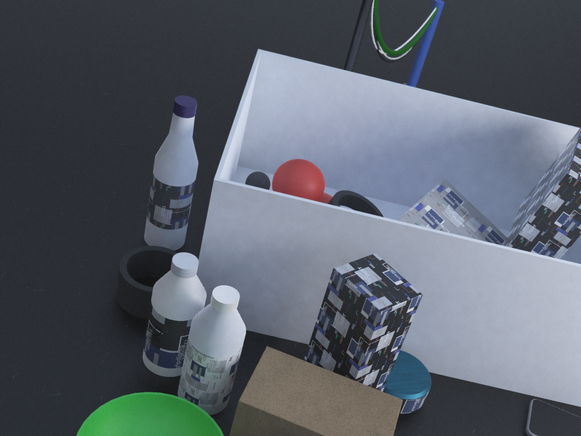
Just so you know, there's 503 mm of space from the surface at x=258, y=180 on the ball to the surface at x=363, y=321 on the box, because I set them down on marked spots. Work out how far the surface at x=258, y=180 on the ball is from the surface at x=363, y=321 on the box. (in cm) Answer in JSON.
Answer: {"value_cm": 50.3}
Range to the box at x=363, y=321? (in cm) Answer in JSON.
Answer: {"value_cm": 101}
